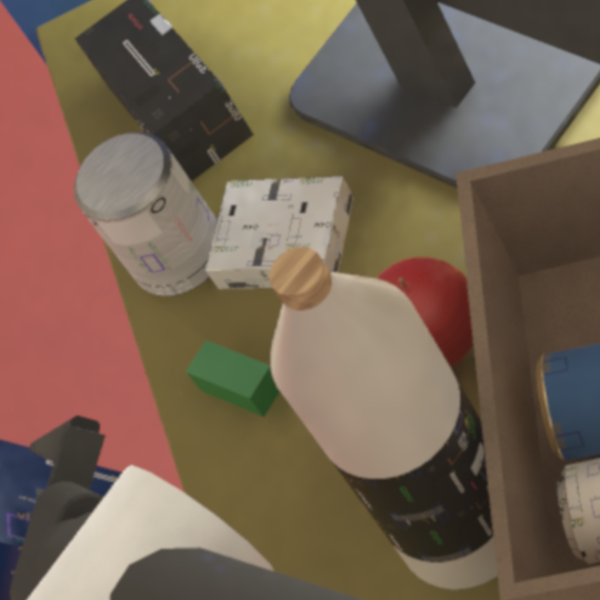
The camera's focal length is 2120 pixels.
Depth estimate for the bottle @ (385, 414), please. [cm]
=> About 116.9 centimeters.
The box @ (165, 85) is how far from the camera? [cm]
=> Looks like 156.6 centimeters.
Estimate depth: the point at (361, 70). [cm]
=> Roughly 158.4 centimeters from the viewpoint.
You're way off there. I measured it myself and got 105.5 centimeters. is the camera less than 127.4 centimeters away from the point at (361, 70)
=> Yes
